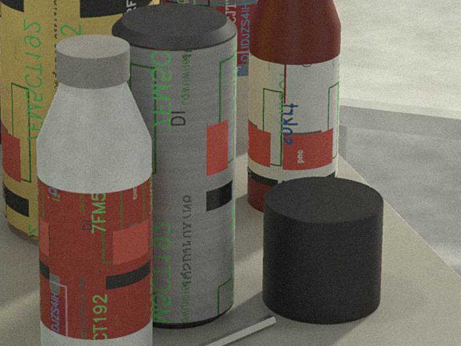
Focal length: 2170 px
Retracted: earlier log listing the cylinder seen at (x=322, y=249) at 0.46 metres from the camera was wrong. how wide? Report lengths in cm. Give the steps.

Distance ≈ 94.7 cm
Edges: (262, 249), (381, 251)
Apparent span = √((381 − 262)² + (251 − 249)²) = 119 px
Physical span = distance × apparent span ÷ focal length = 94.7 × 119 ÷ 2170 = 5.2 cm
